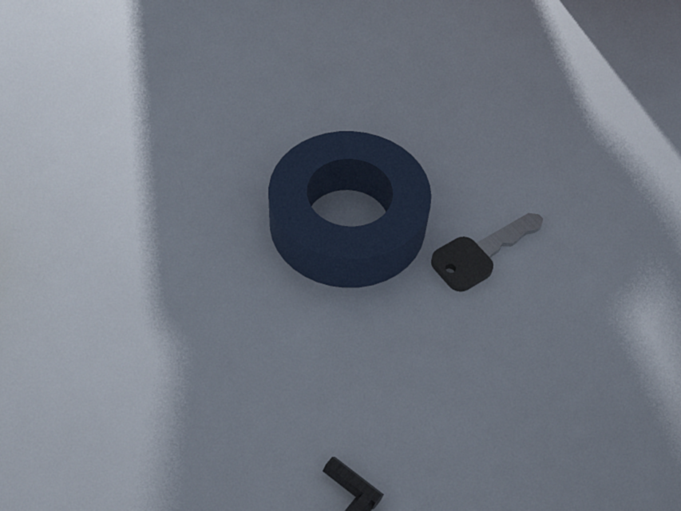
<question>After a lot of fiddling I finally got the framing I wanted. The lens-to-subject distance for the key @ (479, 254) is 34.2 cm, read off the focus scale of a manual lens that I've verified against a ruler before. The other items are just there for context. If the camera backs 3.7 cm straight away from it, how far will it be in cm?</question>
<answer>37.9 cm</answer>
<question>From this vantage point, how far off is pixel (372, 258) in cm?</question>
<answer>~32.1 cm</answer>
